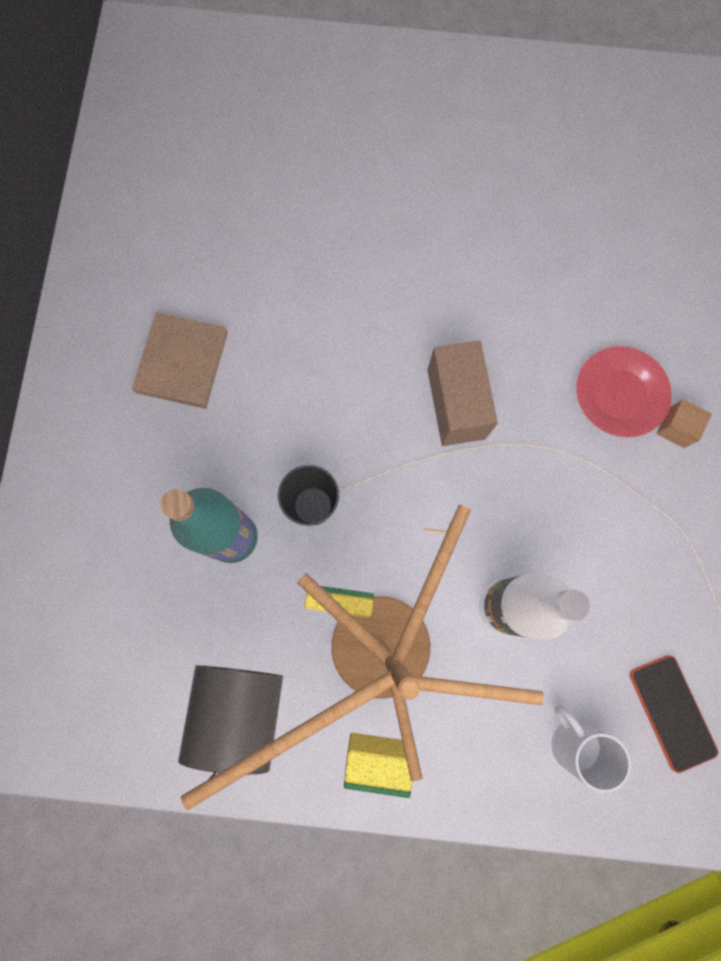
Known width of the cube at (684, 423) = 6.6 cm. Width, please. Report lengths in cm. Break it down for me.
Physical size = 6.6 cm (your figure)
There's nothing to calculate: the width is 6.6 cm.
